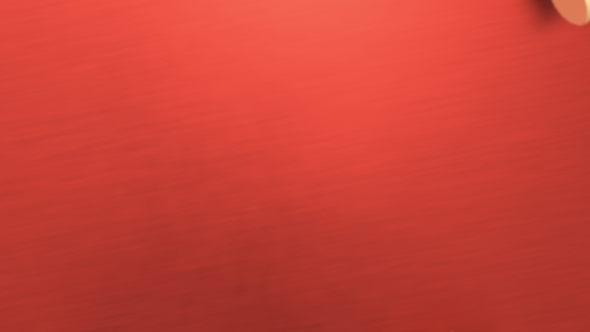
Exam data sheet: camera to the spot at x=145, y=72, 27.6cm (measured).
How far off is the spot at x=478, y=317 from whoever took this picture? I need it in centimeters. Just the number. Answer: 33.8
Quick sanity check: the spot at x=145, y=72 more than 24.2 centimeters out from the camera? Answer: yes
